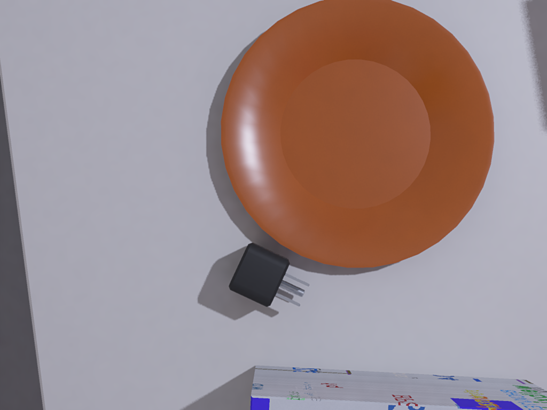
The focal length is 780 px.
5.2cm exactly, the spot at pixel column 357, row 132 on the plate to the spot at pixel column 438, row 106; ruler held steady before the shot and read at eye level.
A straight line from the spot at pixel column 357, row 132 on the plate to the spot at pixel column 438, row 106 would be 5.2cm long.
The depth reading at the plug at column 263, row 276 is 44.8cm.
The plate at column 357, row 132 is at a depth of 48.5cm.
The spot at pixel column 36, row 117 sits 49cm from the camera.
